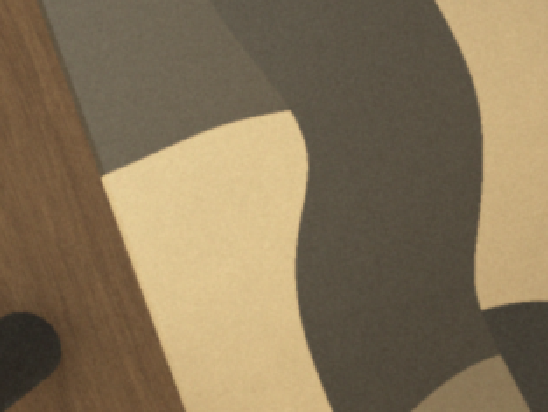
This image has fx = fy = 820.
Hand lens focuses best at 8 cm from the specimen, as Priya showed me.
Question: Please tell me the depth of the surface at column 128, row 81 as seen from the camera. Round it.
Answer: The camera is 18 cm from the surface at column 128, row 81.

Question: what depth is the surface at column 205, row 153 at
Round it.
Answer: Approximately 18 cm.

